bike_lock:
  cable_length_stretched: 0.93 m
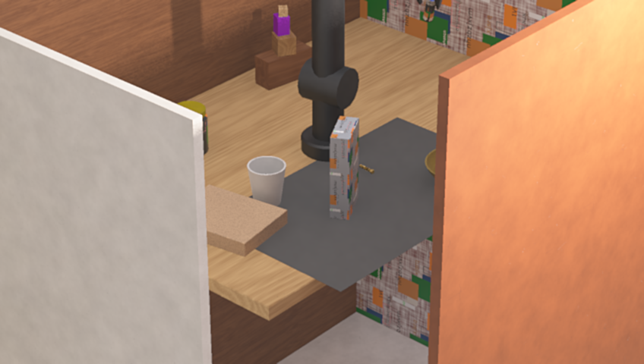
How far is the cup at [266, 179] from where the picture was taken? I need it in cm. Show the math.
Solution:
True size: about 6.3 cm
Edges: (249, 177), (282, 182)
Size in the image = sqrt((282 - 249)^2 + (182 - 177)^2) = 33 px
Focal length: about 1720 px
Distance = focal length * true size / size in the image = 1720 * 6.3 / 33 = 328.4 cm
